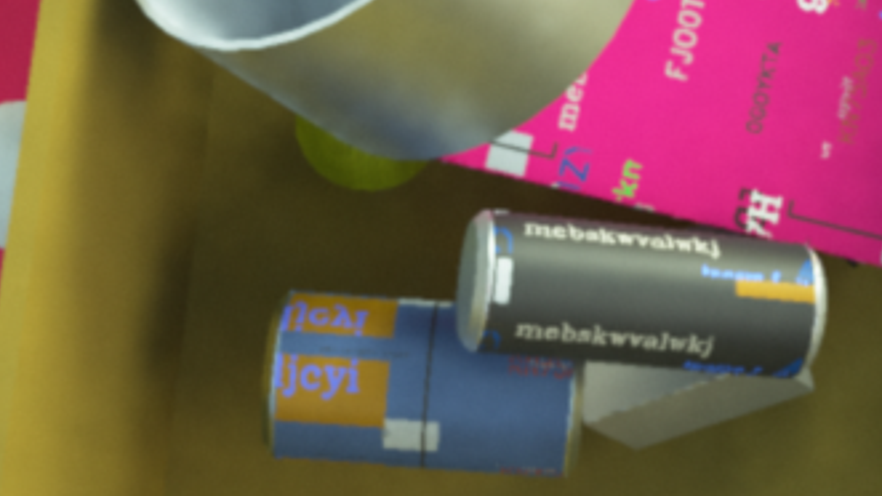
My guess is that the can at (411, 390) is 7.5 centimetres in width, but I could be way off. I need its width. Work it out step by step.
Distance from the camera ≈ 67.9 cm
Endpoints: (417, 468), (429, 301)
Size in the image = √((429 - 417)² + (468 - 301)²) = 167 px
Focal length ≈ 1740 px
Actual size = distance from the camera × size in the image / focal length = 67.9 × 167 / 1740 = 6.5 cm
